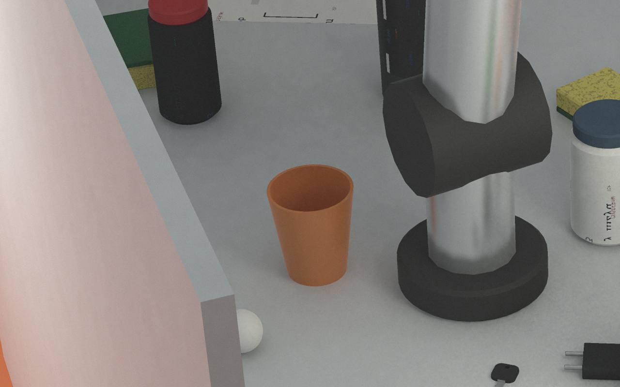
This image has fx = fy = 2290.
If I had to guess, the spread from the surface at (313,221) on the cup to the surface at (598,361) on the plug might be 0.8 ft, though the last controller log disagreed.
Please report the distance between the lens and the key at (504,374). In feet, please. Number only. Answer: 6.6
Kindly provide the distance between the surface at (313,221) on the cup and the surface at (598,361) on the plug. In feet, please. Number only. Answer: 1
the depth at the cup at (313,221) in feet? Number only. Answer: 6.9
